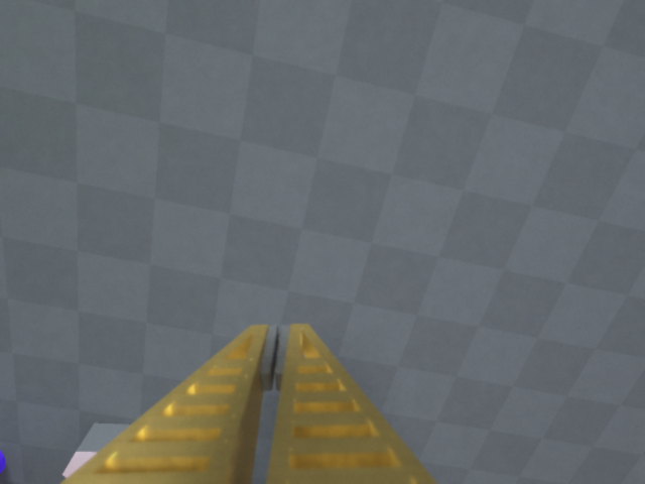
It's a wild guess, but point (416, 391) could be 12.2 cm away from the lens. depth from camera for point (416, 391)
19.8 cm
